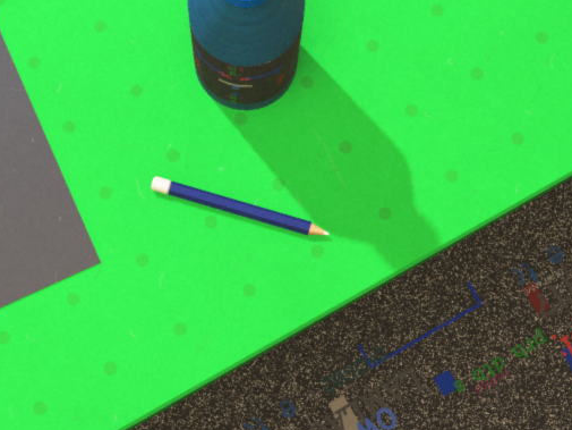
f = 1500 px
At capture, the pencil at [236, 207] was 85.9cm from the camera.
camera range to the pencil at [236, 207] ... 85.9cm
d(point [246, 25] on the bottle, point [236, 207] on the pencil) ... 14.5cm
